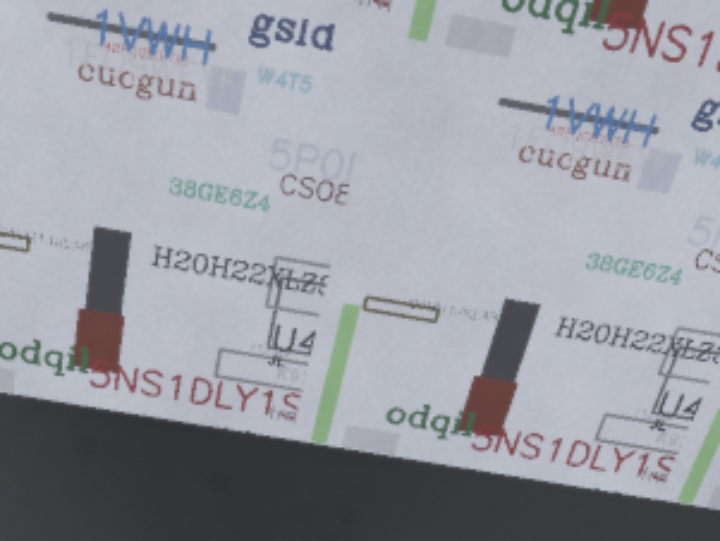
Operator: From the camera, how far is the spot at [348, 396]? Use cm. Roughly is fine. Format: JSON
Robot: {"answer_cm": 12}
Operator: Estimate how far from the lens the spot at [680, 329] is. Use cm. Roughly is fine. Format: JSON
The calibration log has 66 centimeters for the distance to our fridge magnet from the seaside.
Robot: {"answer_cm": 12}
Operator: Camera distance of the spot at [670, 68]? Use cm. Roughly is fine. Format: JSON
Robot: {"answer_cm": 11}
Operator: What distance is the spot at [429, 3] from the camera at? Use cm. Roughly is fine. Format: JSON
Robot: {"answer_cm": 11}
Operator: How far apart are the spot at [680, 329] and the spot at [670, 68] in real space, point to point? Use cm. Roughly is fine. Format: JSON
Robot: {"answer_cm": 3}
